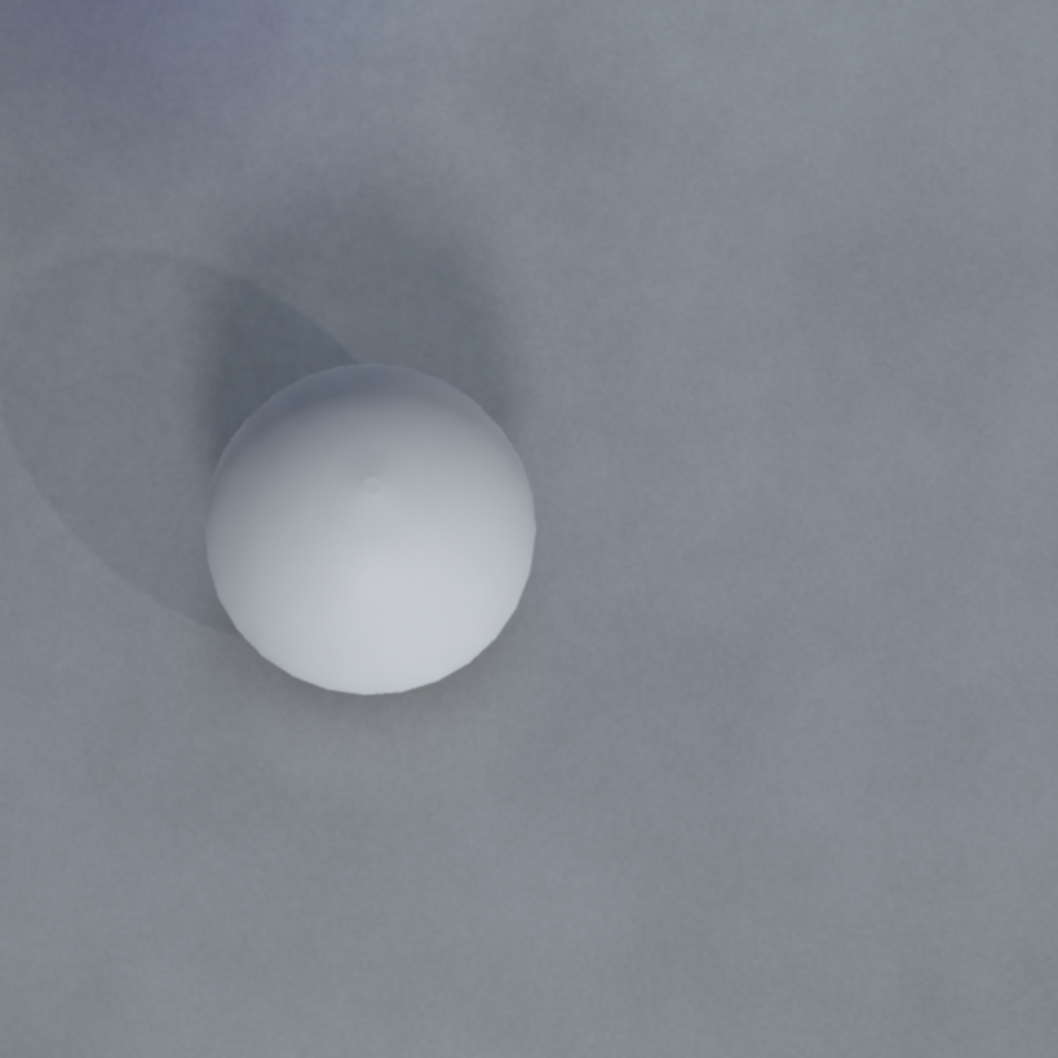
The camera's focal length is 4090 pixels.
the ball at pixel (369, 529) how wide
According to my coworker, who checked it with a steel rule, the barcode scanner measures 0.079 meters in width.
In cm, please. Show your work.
Distance from the camera ≈ 52.0 cm
Endpoints: (207, 540), (533, 517)
Apparent size = √((533 − 207)² + (540 − 517)²) = 327 px
Real size = distance from the camera × apparent size ÷ focal length = 52.0 × 327 ÷ 4090 = 4.2 cm
